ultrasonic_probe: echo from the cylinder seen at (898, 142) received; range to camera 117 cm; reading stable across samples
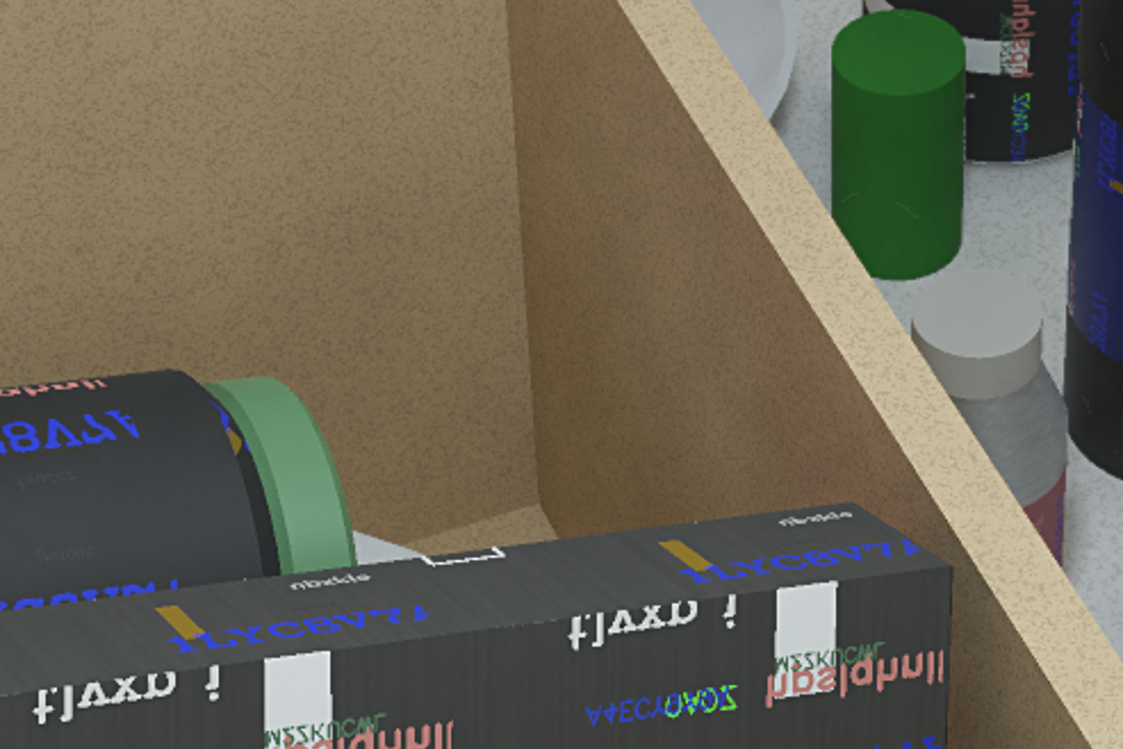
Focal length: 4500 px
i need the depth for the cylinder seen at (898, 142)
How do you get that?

Distance from the camera ≈ 117.0 cm, as given
Answer: 117.0 cm
